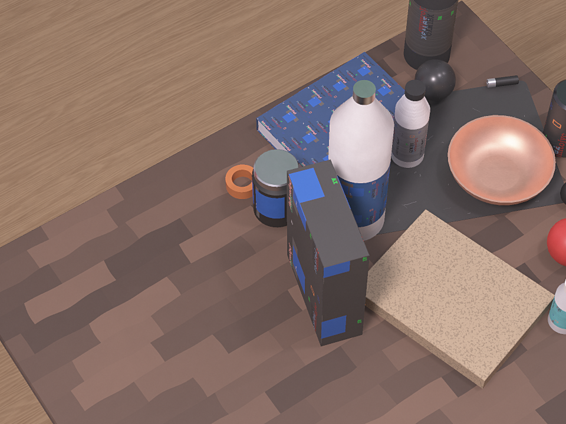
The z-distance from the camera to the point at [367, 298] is 1.95 m.
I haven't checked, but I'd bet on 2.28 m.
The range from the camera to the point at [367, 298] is 1.95 m.
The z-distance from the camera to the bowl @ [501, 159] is 2.11 m.
